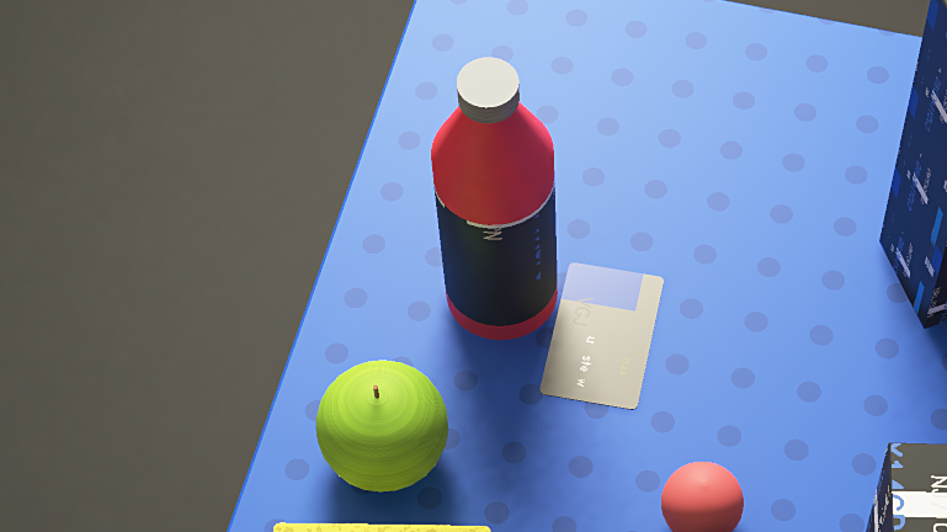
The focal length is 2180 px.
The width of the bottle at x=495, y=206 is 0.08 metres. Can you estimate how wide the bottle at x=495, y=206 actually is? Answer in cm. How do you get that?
True span ≈ 8.0 cm (given)
No estimate is needed, so the answer is 8.0 cm.
